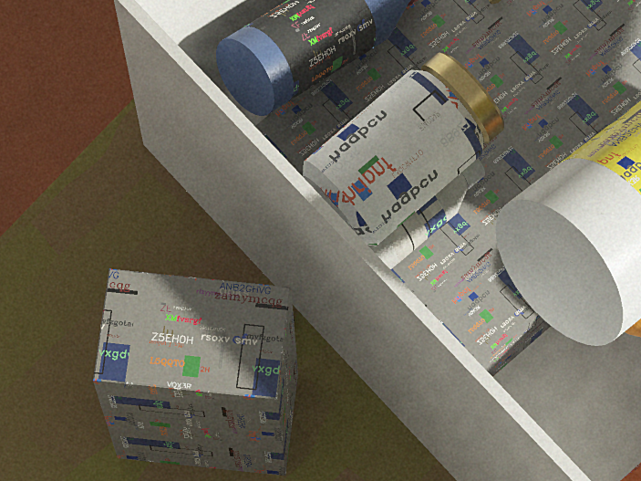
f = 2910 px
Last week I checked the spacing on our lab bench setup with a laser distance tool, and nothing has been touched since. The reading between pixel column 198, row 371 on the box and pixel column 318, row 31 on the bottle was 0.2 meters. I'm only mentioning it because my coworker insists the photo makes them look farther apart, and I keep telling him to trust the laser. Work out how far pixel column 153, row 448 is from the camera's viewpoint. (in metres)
1.5 meters.
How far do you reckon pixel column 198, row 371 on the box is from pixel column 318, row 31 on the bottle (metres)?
0.2 meters.
